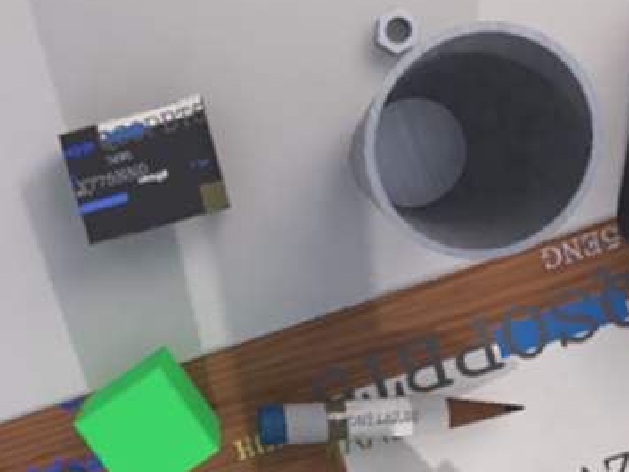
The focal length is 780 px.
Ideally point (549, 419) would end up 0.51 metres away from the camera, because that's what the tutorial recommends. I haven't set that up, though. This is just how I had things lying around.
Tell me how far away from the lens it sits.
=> 0.369 metres
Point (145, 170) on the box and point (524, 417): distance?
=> 0.203 metres
